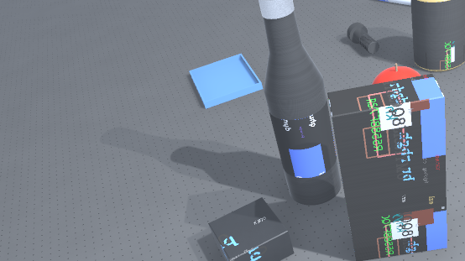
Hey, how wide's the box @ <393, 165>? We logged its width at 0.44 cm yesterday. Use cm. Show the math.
0.44 cm can't be right, so I'll go by the picture.
Distance ≈ 45.2 cm
Edges: (342, 177), (445, 159)
Apparent size = √((445 − 342)² + (177 − 159)²) = 105 px
Focal length ≈ 540 px
Actual size = distance × apparent size ÷ focal length = 45.2 × 105 ÷ 540 = 8.8 cm
